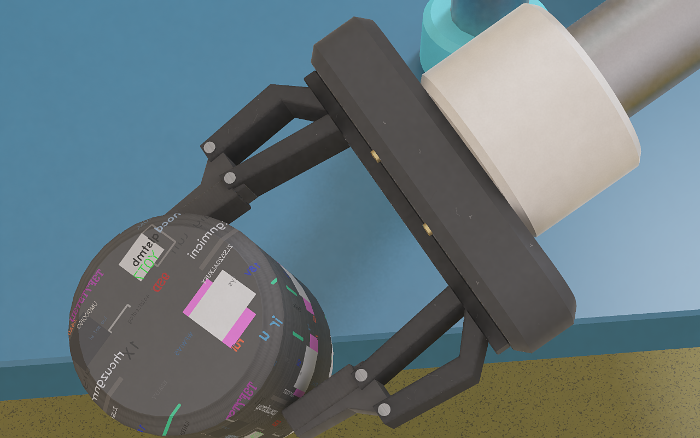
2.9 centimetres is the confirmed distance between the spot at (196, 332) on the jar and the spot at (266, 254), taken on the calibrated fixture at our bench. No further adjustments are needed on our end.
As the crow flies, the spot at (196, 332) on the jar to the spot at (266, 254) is 2.9 centimetres.
